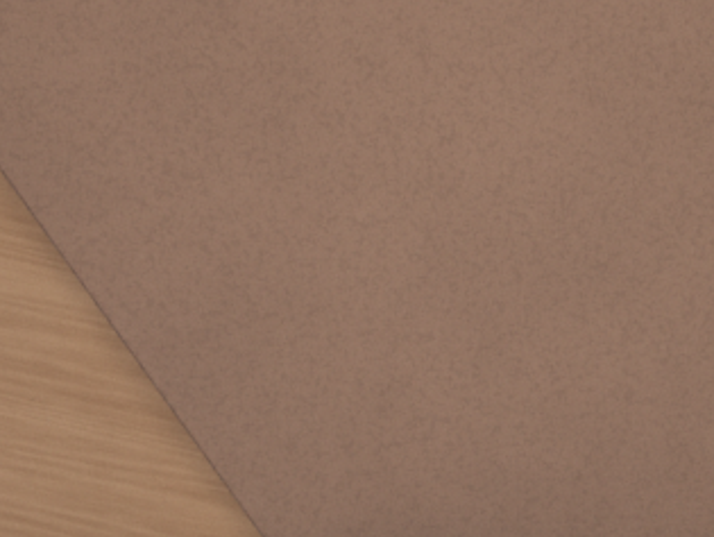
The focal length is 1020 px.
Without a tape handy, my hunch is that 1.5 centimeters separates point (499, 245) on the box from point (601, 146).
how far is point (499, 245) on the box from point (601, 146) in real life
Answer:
Looks like 3 centimeters.
